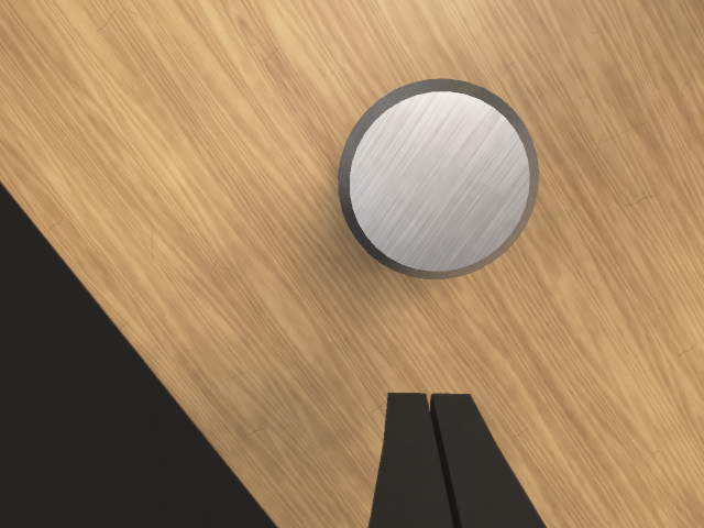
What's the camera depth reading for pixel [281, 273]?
32.3cm
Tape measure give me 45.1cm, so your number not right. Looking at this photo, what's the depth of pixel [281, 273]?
45.1cm
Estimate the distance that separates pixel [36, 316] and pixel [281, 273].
79.4cm
